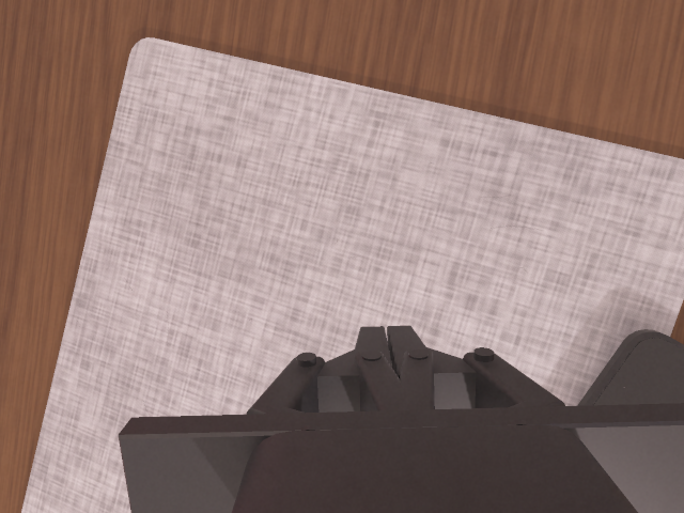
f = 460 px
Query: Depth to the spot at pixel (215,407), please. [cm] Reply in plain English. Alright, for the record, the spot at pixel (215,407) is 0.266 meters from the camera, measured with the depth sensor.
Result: 26.6cm.
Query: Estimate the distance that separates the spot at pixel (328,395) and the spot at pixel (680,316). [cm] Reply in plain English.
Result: It comes to 18.7cm.
